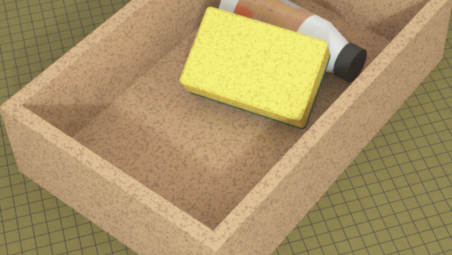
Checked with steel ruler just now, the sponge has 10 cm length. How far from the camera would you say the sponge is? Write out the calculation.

Actual size = 10.0 cm (as stated)
Opposite edges: (192, 46), (320, 87)
Size in the image = sqrt((320 - 192)^2 + (87 - 46)^2) = 134 px
Focal length: about 960 px
Depth = focal length * actual size / size in the image = 960 * 10.0 / 134 = 71.6 cm
